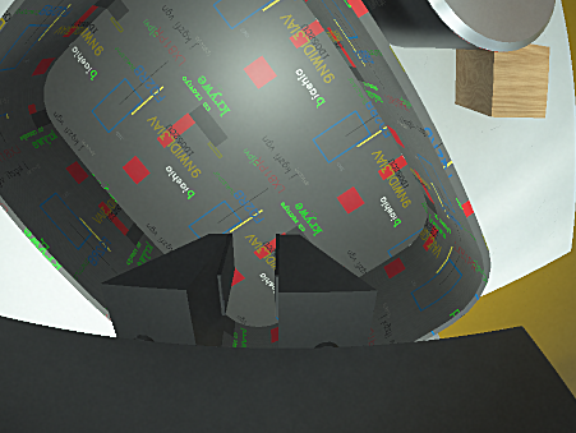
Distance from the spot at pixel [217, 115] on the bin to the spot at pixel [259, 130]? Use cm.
~3 cm
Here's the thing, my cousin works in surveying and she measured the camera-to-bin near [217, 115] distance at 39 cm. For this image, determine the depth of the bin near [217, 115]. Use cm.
39 cm
